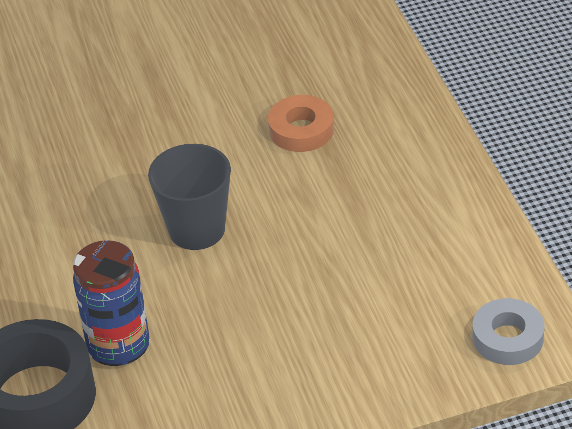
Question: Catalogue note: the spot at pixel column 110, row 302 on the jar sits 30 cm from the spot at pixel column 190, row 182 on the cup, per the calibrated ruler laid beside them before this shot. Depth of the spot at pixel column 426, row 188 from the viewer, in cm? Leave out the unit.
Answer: 248

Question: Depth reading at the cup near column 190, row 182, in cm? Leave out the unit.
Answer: 244

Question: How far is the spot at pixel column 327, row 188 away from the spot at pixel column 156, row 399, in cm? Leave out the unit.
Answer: 42

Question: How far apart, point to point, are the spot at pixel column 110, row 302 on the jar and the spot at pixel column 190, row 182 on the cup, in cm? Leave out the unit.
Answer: 30

